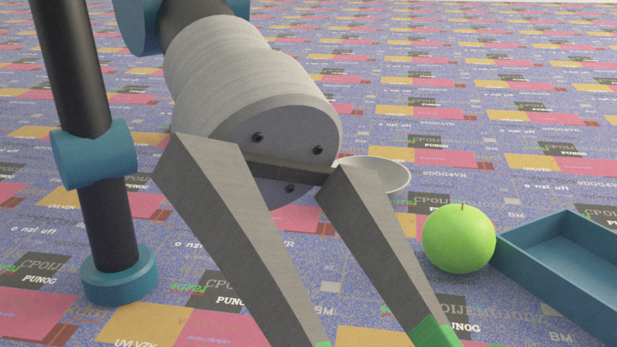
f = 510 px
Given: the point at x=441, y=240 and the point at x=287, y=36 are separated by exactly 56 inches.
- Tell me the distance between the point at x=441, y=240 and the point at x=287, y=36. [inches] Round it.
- 56 inches
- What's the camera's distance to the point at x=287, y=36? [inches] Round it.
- Around 73 inches
